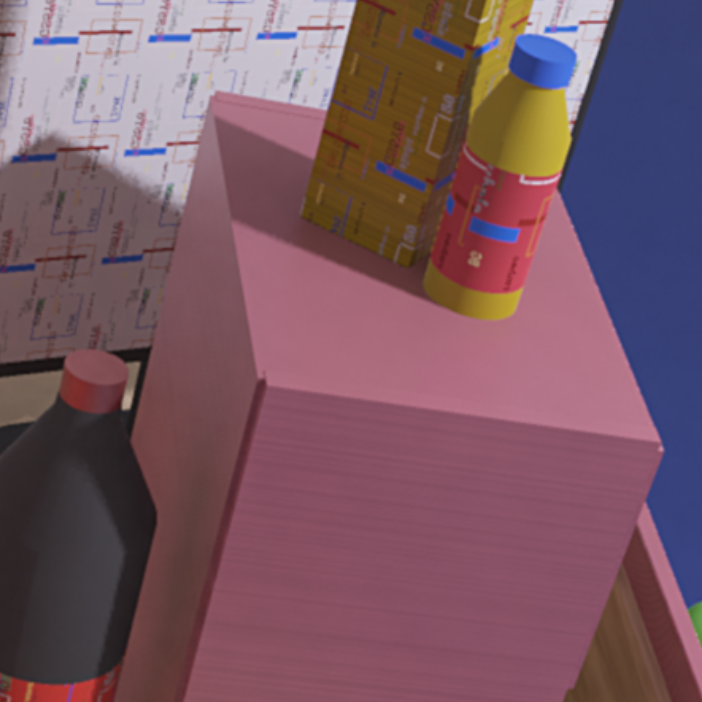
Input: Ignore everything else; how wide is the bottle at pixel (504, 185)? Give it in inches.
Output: 2 in.
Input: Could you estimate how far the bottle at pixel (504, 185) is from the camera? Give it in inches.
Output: 44 in.
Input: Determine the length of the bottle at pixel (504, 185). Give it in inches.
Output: 5 in.
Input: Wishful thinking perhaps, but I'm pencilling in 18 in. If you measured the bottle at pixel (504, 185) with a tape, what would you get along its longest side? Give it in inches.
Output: 5 in.
